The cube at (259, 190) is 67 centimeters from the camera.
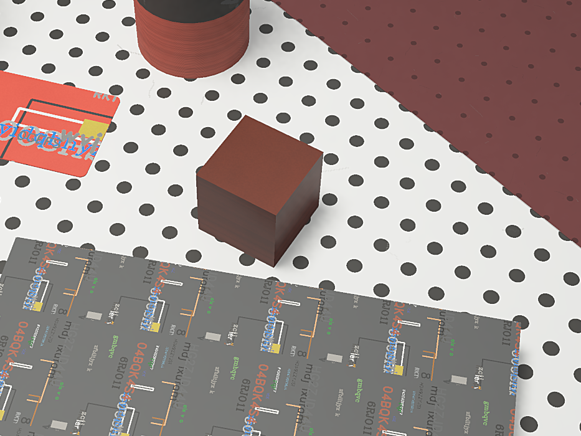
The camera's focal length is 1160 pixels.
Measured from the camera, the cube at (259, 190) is 67 centimeters away.
